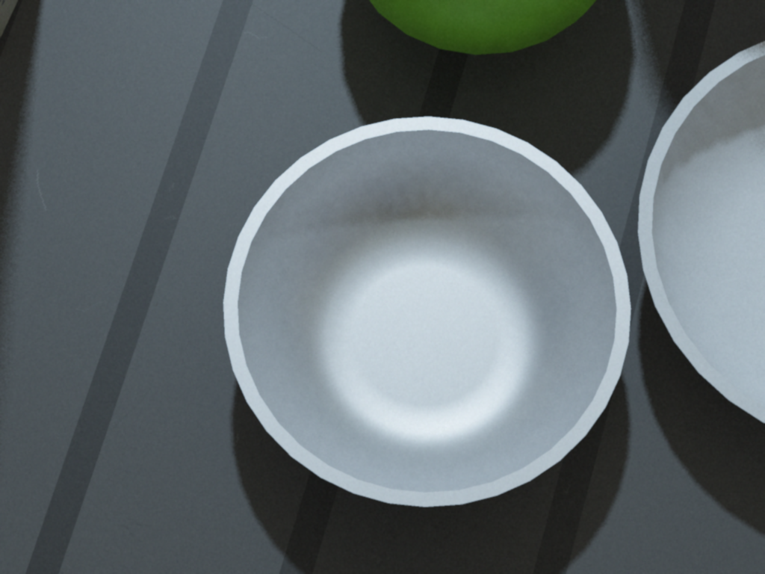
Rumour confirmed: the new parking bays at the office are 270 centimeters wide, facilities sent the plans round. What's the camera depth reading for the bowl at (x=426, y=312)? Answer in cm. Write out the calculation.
Actual size ≈ 8.7 cm
Endpoints: (225, 325), (629, 298)
Apparent size = √((629 - 225)² + (325 - 298)²) = 405 px
Focal length ≈ 1960 px
Distance from the camera = focal length · actual size / apparent size = 1960 · 8.7 / 405 = 42.1 cm
